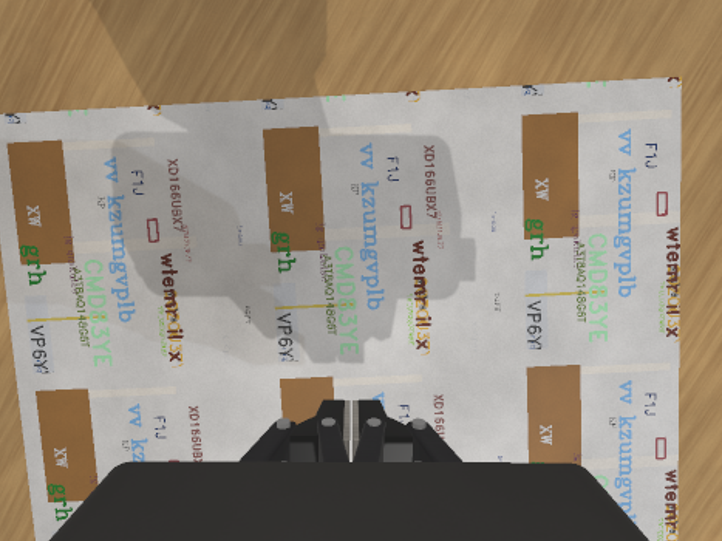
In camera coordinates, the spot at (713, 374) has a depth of 8.1 in.
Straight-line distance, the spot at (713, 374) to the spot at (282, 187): 8.2 in.
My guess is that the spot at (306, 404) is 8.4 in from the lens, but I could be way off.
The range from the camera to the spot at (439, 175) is 7.4 in.
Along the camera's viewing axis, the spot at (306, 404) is 8.1 in out.
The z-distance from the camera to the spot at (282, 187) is 7.4 in.
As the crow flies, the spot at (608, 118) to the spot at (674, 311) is 3.5 in.
